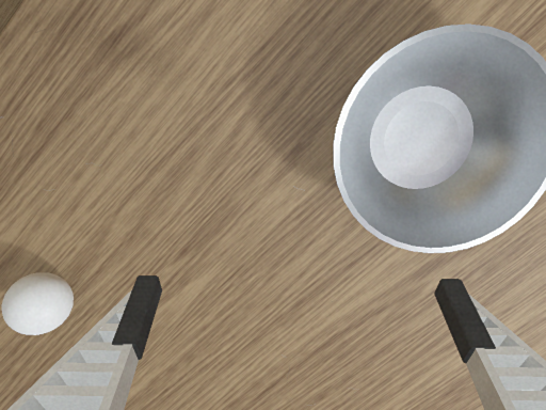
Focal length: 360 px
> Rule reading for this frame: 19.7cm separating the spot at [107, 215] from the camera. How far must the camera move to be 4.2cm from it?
15.5cm
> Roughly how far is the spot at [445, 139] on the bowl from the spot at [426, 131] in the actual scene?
1cm
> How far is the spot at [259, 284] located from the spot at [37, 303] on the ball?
11.3cm
